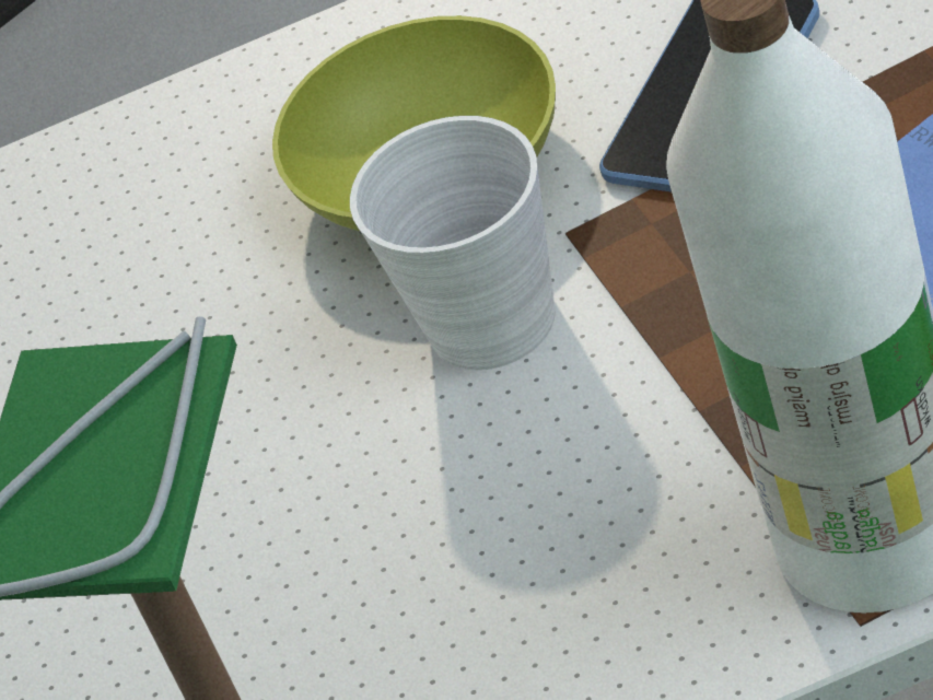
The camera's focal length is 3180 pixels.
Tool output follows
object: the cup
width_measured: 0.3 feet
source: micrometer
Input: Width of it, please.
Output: 0.3 feet
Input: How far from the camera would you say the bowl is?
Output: 6.2 feet
